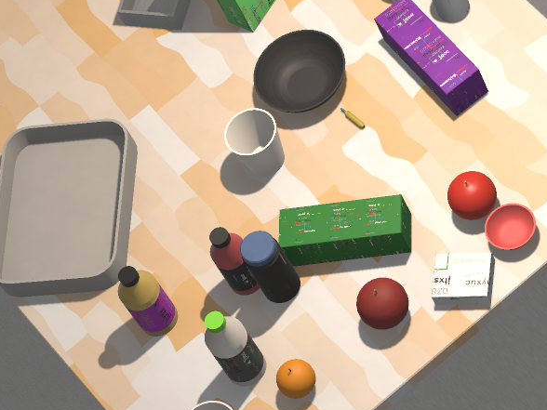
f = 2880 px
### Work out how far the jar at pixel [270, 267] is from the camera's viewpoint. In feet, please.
14.3 ft.

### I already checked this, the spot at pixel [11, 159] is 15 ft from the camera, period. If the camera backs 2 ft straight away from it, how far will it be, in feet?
17 ft.

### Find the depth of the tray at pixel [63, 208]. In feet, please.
14.8 ft.

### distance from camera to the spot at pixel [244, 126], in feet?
14.5 ft.

